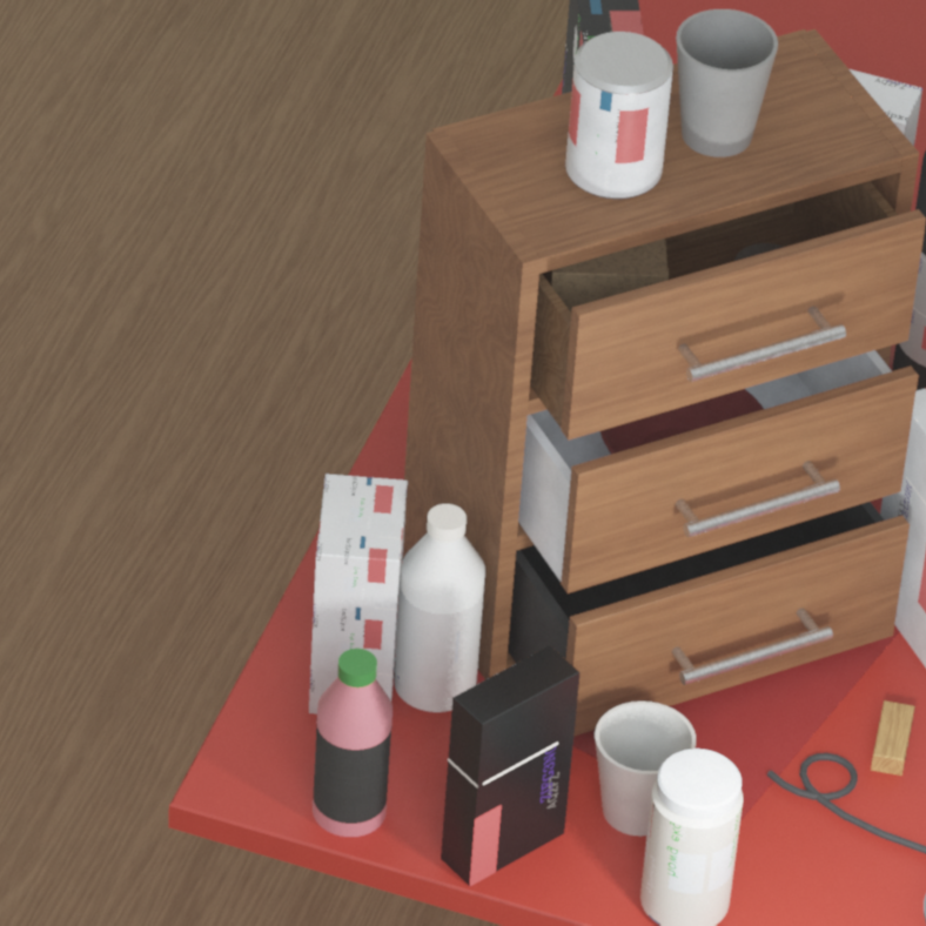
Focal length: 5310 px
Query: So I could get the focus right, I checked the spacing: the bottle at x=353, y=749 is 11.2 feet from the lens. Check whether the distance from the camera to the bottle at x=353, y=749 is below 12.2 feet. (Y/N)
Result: Y
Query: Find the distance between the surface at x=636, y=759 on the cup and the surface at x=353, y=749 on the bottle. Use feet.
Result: 0.7 feet
